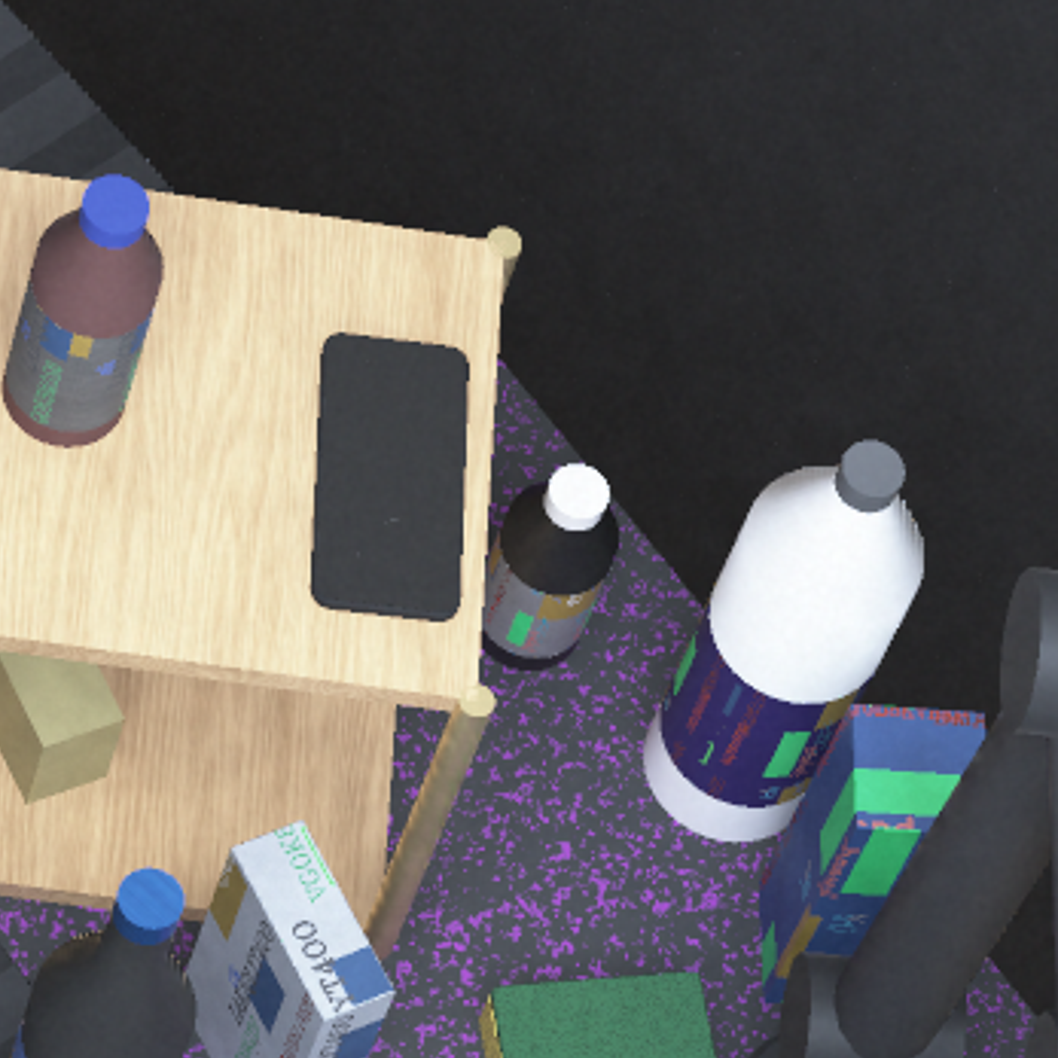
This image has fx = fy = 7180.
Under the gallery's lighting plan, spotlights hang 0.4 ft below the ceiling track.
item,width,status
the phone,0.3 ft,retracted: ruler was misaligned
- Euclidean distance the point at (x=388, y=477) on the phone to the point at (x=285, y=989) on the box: 0.8 ft
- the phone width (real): 0.2 ft
